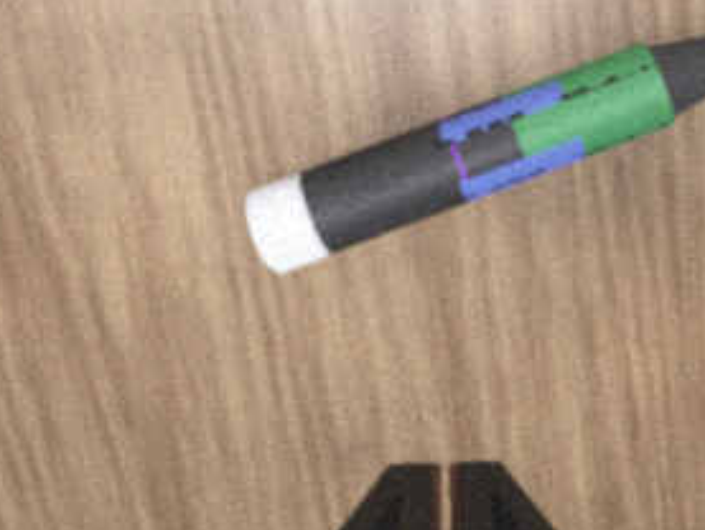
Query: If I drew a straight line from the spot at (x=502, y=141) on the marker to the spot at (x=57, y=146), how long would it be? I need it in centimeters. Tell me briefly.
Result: They're about 8.7 cm apart.
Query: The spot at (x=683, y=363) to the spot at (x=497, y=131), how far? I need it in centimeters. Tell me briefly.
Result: Close to 7.4 cm.
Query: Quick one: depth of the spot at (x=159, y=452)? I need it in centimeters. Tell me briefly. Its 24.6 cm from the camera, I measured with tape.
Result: That's 24.6 cm.
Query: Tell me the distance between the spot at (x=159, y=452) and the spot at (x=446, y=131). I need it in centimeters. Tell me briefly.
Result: It comes to 9.8 cm.
